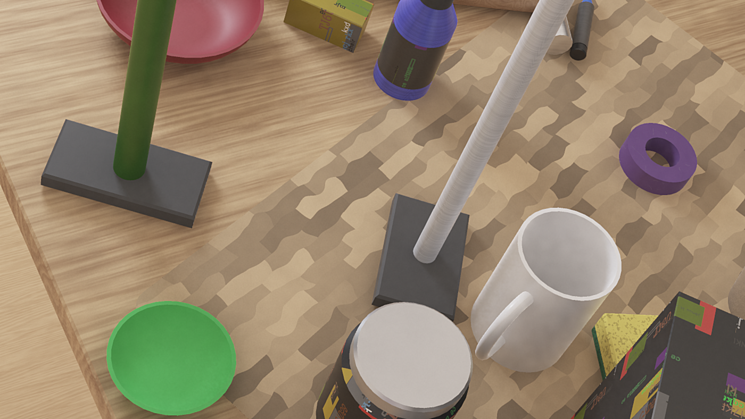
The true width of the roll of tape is 6.3 centimeters.
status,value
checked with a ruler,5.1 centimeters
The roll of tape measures 5.1 centimeters across.
